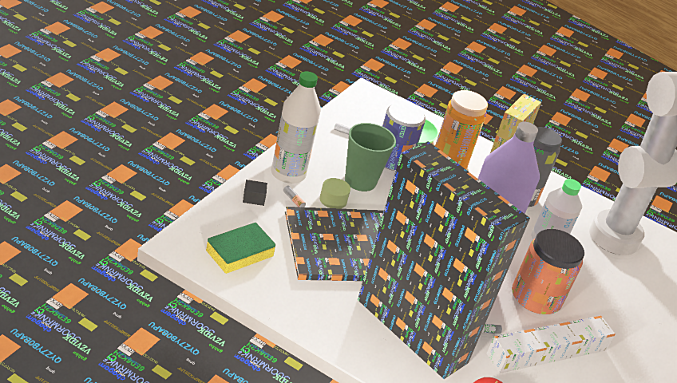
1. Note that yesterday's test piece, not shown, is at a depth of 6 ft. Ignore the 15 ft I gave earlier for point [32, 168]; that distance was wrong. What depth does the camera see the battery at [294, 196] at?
About 5.4 ft
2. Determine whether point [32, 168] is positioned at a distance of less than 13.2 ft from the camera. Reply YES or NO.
YES
